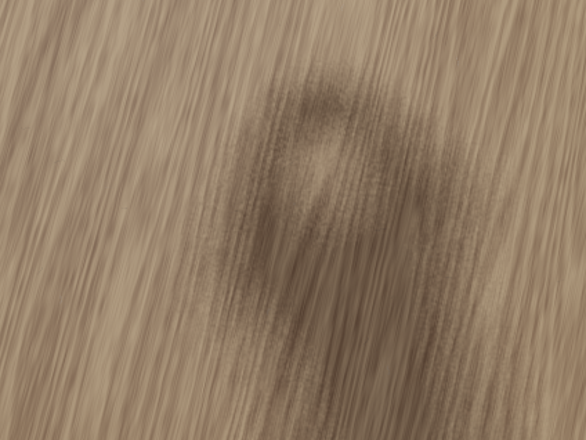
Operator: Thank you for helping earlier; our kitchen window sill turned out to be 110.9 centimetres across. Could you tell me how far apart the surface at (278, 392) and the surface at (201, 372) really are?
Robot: Somewhere around 4.1 centimetres.
